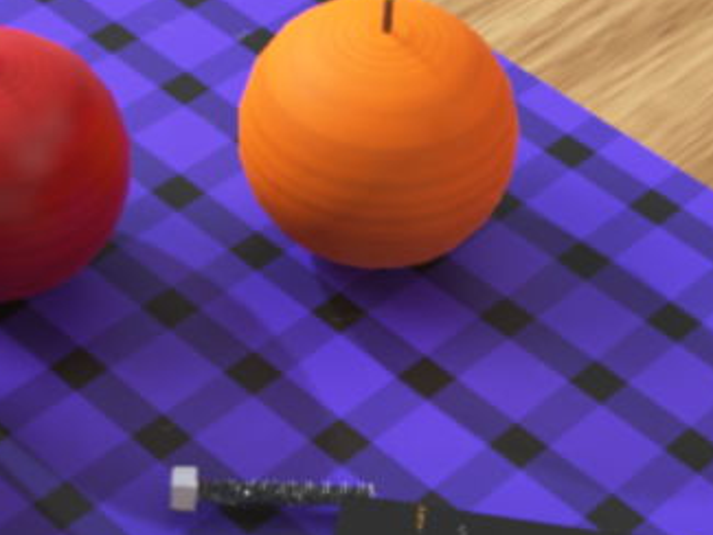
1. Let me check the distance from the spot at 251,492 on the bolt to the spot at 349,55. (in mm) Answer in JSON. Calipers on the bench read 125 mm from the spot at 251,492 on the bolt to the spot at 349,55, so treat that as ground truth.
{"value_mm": 125}
